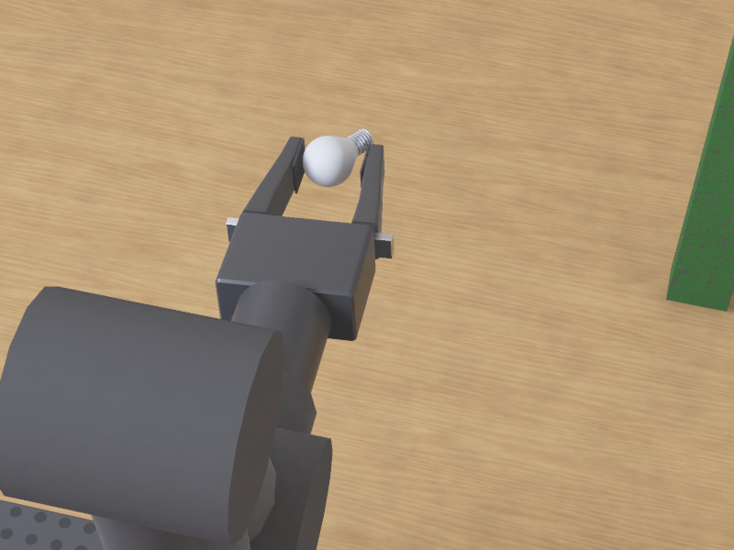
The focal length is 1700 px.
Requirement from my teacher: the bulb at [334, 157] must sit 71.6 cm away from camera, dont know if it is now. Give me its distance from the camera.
around 103.5 cm

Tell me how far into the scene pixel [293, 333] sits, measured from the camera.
around 91.1 cm

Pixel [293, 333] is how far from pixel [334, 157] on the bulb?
around 16.3 cm

